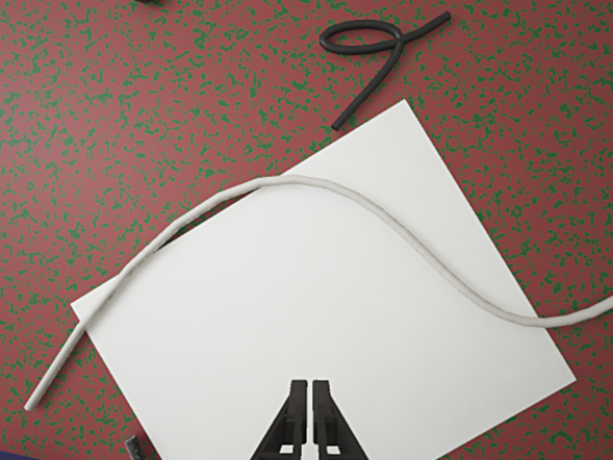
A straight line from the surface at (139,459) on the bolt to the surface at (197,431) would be 3.9 cm long.
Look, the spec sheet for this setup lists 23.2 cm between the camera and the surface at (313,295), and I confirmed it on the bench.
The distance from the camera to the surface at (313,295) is 23.2 cm.
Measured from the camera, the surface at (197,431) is 23.4 cm away.
